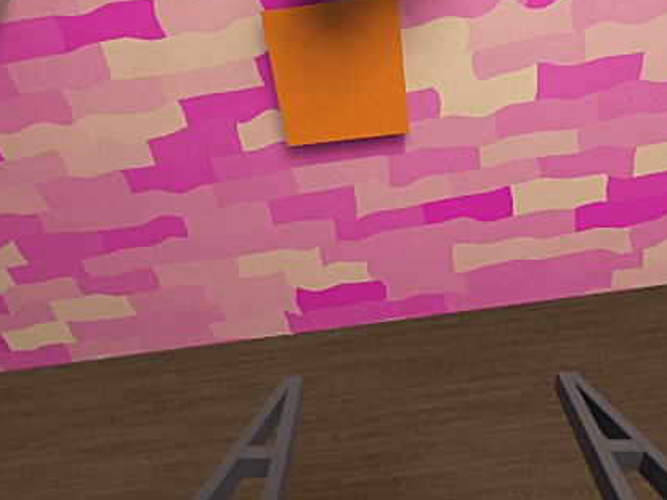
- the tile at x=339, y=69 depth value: 10.3 inches
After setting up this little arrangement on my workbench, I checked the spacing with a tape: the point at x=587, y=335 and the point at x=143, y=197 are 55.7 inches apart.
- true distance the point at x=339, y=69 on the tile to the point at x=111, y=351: 10.9 inches
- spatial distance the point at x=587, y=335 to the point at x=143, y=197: 55.7 inches
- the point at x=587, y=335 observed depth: 54.3 inches
